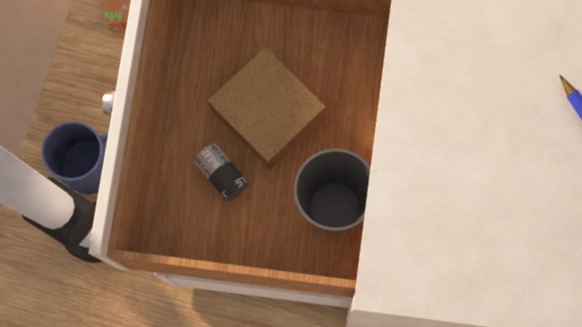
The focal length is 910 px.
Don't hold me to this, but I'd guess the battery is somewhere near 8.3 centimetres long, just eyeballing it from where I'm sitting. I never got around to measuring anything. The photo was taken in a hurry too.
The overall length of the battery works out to 6.5 centimetres.
